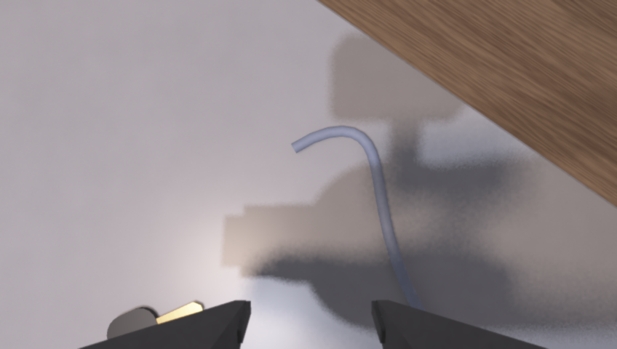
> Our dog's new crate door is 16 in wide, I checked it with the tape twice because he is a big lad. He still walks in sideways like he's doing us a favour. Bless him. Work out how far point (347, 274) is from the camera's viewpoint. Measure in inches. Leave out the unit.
7.4
